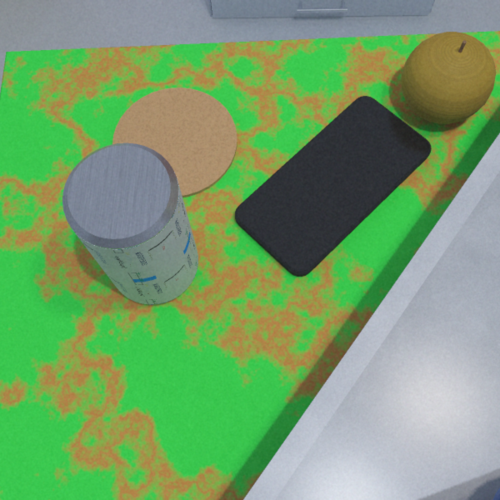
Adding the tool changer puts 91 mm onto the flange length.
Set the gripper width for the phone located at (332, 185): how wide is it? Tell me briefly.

I'd put it at 74 mm.

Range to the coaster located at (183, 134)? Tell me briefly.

Roughly 482 mm.

